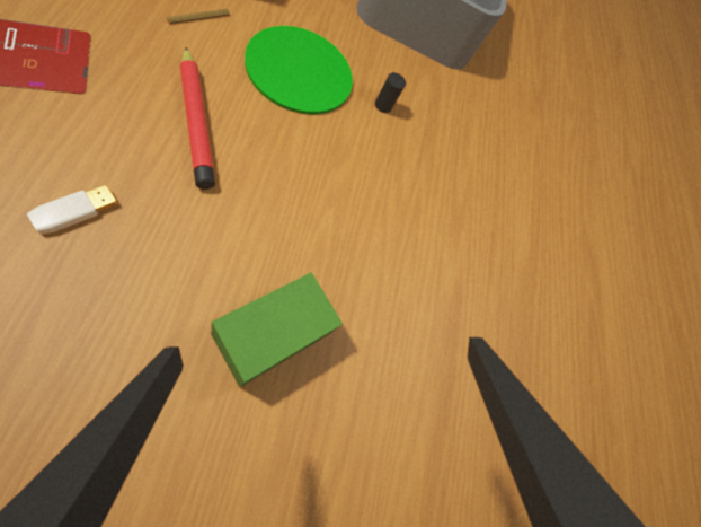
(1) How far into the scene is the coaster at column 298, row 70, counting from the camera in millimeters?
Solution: Around 330 millimetres.
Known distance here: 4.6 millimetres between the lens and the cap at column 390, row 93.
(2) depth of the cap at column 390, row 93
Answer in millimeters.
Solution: Roughly 328 millimetres. The 4.6 millimetres figure must have the wrong number or unit.
